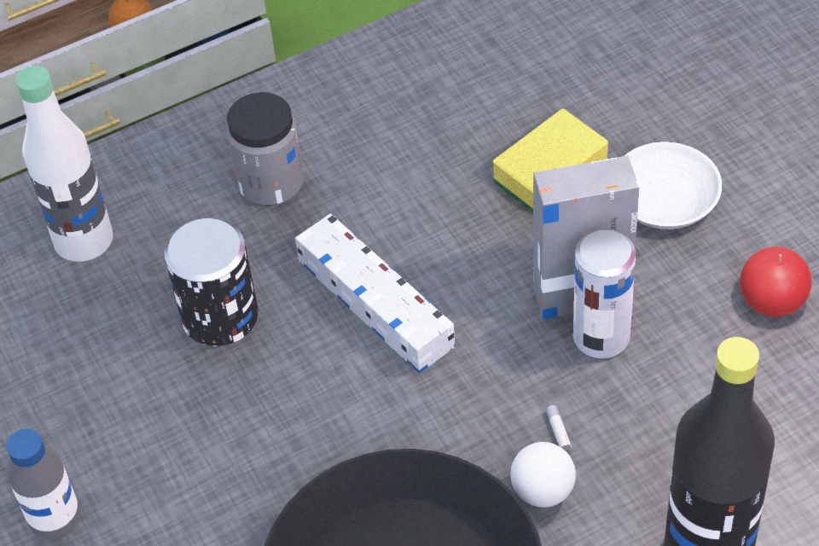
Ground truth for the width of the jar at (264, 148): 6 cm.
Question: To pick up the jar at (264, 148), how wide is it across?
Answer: 6 cm

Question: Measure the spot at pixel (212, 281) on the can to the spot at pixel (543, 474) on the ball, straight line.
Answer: 31 cm

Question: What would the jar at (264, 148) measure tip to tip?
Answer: 10 cm

